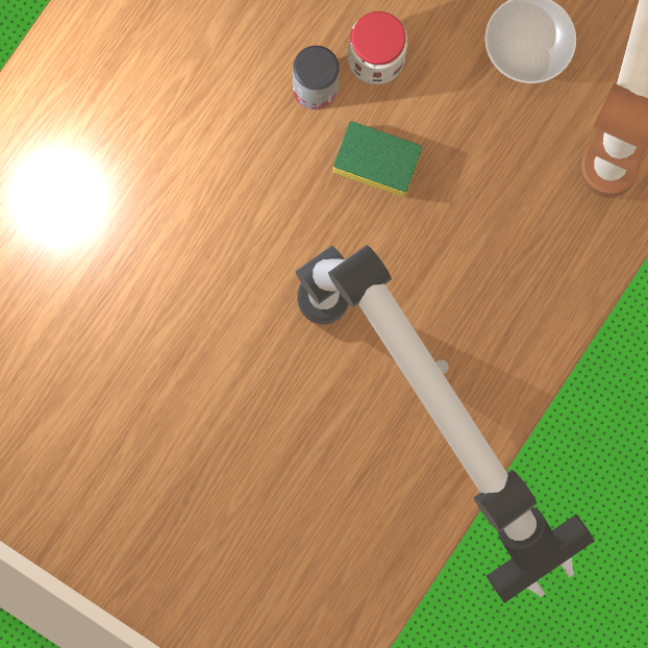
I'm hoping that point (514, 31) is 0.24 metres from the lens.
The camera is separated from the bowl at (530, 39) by 5.18 metres.
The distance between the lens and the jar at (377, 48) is 5.06 metres.
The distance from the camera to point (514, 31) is 5.18 metres.
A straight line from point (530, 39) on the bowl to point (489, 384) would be 0.52 metres long.
